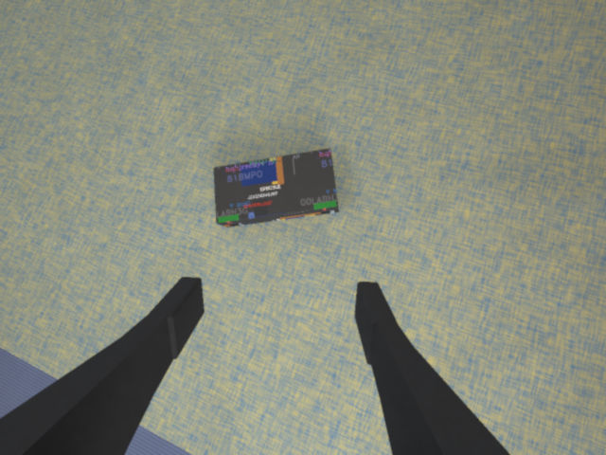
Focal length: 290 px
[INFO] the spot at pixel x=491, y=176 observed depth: 0.358 m.
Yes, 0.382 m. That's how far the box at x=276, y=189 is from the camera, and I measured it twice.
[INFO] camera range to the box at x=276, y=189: 0.382 m.
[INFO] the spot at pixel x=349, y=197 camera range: 0.402 m.
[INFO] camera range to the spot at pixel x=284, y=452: 0.36 m.
